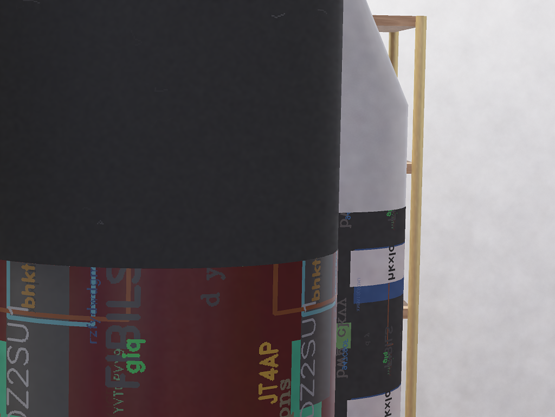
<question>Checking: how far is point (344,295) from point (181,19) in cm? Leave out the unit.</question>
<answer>21.3</answer>
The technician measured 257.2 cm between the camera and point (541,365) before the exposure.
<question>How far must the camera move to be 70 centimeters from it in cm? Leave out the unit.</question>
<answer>187.2</answer>
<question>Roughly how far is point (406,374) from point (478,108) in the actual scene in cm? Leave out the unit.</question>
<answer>67.4</answer>
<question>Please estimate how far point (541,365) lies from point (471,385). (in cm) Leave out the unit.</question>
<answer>13.3</answer>
